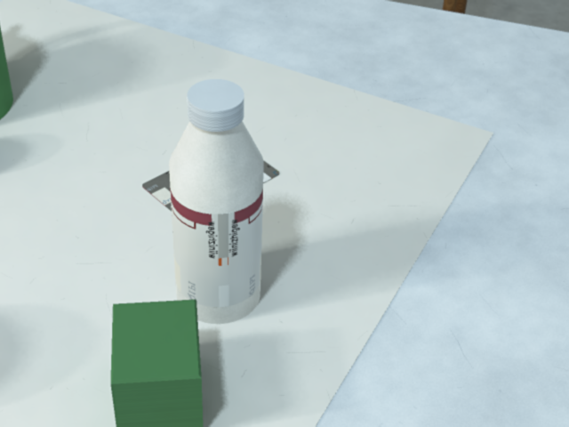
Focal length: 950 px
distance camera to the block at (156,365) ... 491 mm
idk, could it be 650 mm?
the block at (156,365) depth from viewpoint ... 491 mm
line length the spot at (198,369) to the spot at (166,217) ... 182 mm
